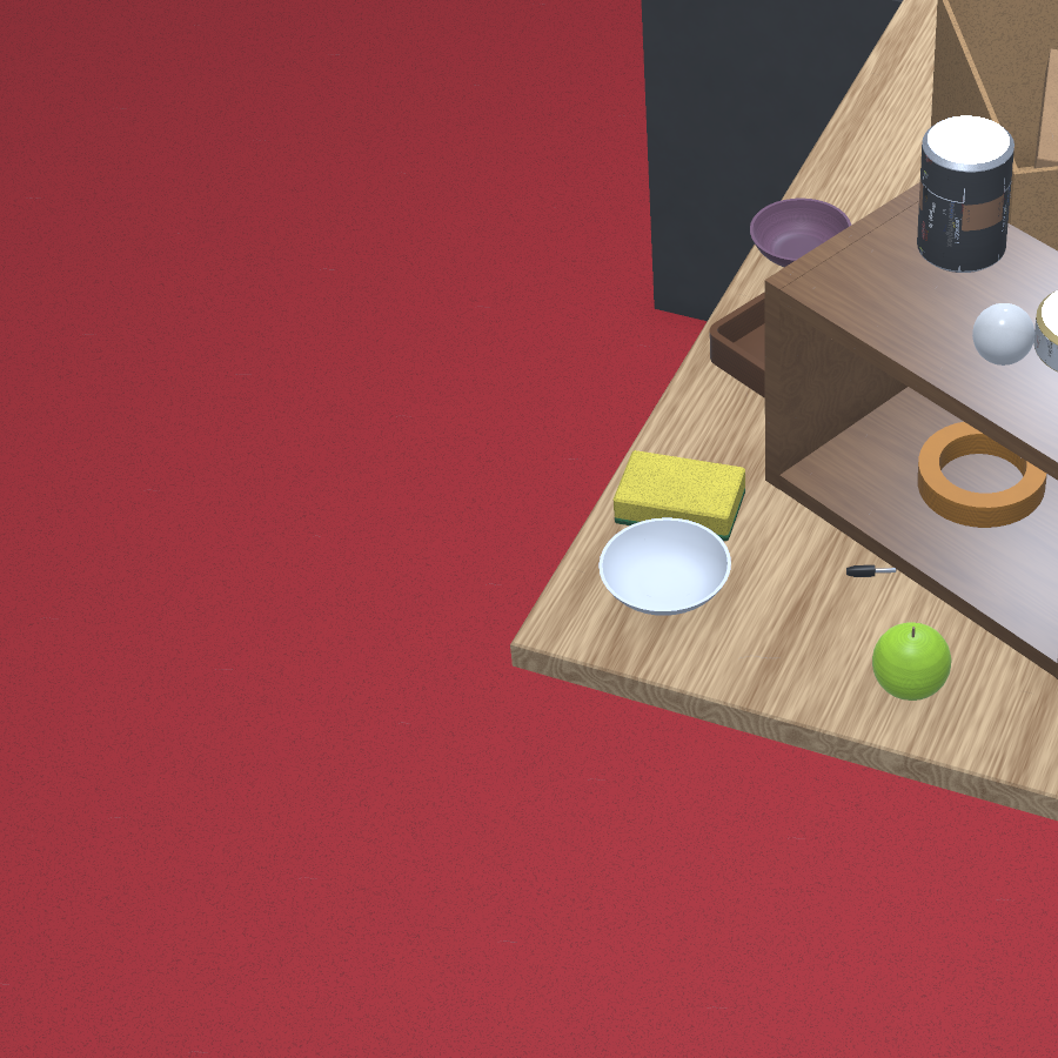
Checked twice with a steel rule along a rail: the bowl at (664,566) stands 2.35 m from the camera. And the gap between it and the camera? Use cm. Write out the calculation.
Depth ≈ 235.0 cm (your figure)
So the depth is 235.0 cm.
